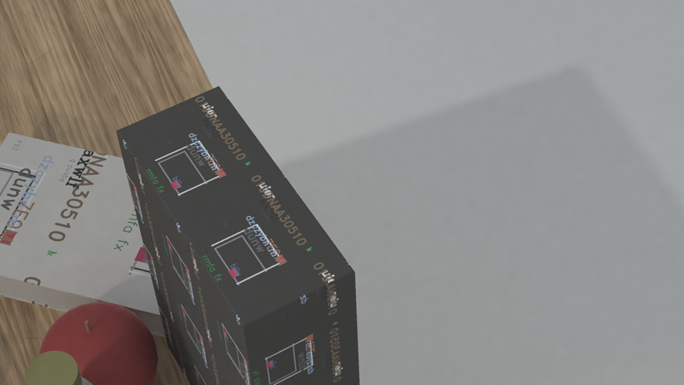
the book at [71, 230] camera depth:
0.972 meters
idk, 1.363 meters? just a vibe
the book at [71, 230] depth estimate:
0.972 meters
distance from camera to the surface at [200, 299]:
0.756 meters
